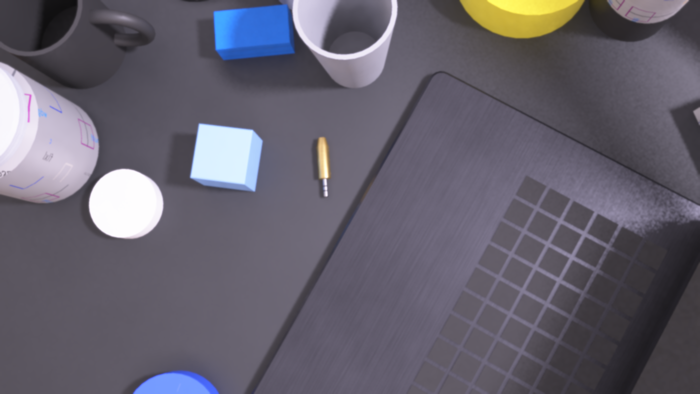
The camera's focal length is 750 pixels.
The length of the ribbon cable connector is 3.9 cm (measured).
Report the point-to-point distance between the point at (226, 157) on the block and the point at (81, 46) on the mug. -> Around 12.7 cm.
